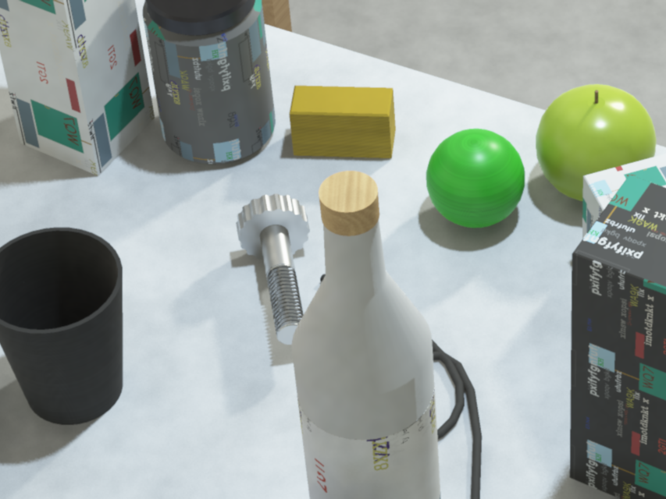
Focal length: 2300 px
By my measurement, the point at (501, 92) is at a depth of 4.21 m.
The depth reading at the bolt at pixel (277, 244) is 2.09 m.
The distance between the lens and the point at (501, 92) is 4.21 m.
